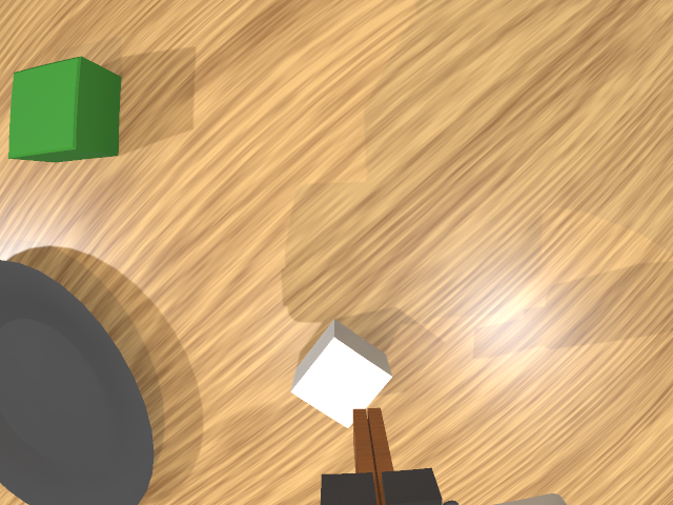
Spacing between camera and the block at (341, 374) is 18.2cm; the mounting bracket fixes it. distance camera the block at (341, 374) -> 18.2cm
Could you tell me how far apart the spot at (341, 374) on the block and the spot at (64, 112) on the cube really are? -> About 16.7cm
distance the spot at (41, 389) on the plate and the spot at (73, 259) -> About 8.8cm
